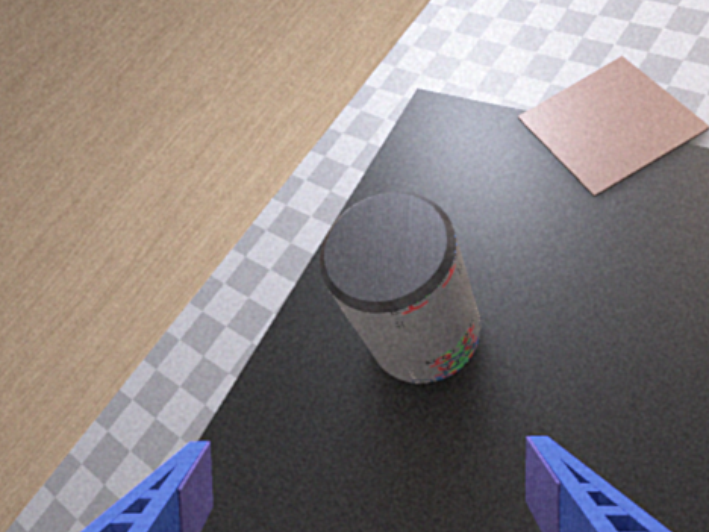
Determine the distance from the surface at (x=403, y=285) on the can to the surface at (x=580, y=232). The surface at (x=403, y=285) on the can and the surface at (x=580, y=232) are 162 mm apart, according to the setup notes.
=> No need to estimate: it's 162 mm.
